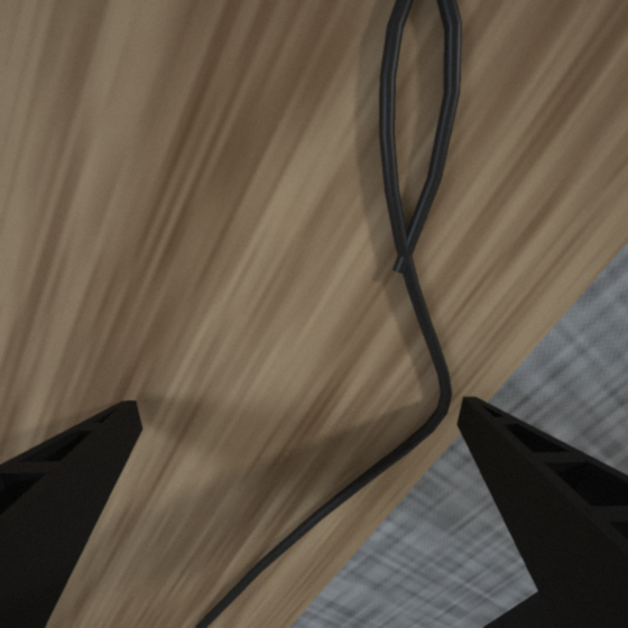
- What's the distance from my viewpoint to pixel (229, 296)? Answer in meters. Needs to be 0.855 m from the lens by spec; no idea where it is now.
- 0.094 m
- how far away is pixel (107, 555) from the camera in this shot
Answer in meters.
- 0.129 m
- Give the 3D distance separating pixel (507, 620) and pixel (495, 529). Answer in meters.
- 2.434 m
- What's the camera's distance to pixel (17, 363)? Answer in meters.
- 0.097 m
